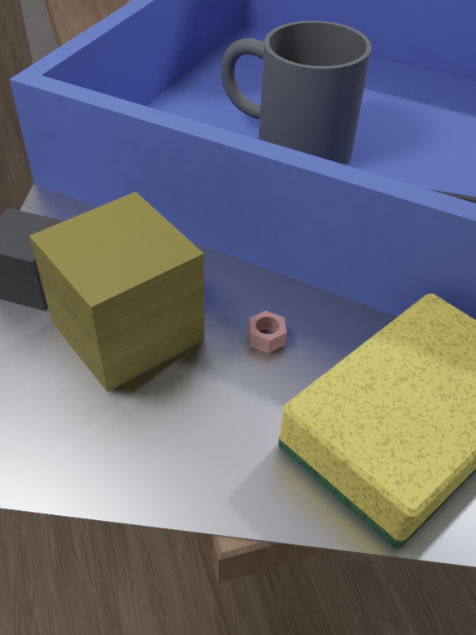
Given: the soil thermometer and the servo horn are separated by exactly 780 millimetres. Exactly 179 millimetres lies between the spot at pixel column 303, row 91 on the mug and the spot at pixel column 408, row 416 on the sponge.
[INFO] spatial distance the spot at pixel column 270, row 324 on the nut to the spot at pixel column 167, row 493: 90 millimetres.
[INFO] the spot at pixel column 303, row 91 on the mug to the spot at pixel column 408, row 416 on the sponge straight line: 179 millimetres.
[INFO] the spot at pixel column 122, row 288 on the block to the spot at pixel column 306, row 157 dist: 97 millimetres.
